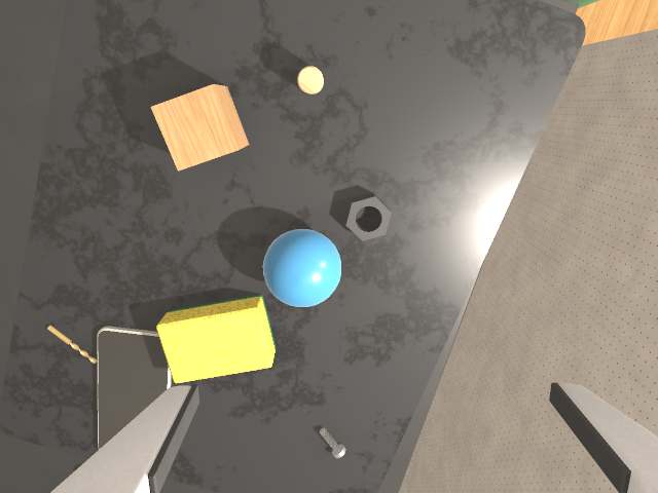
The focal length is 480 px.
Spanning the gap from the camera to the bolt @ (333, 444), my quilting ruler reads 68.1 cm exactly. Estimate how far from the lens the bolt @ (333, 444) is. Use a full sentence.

The z-distance from the camera to the bolt @ (333, 444) is 68.1 cm.

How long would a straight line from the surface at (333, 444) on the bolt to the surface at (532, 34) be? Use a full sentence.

A straight line from the surface at (333, 444) on the bolt to the surface at (532, 34) would be 58.5 cm long.

